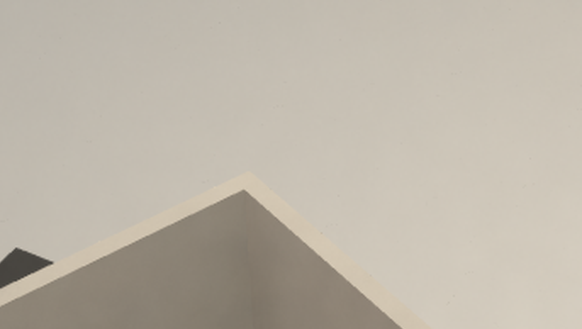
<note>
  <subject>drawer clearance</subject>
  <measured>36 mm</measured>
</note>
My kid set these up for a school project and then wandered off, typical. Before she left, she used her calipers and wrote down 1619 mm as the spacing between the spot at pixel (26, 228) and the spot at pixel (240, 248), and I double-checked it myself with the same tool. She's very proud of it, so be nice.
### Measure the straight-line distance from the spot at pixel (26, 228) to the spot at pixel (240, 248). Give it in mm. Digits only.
1619

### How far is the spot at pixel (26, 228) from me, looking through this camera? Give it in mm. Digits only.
2171

